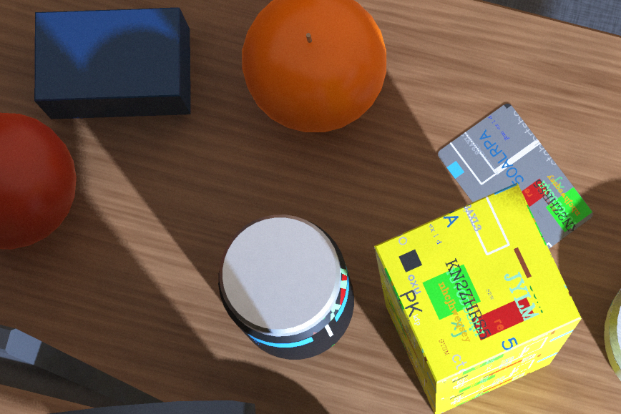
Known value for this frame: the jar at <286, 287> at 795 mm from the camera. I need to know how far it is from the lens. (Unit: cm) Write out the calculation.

Distance ≈ 79.5 cm (from the question)
Answer: 79.5 cm
